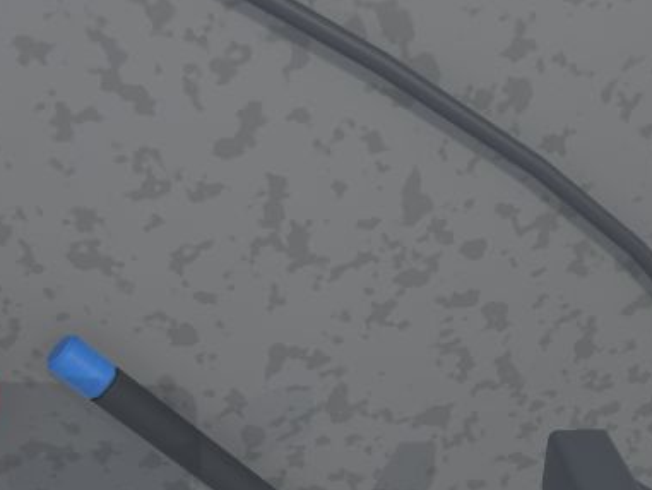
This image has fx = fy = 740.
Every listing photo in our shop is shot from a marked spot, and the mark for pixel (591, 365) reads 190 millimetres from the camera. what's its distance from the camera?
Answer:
190 millimetres from the camera.
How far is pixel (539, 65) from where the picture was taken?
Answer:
The depth is 154 millimetres.
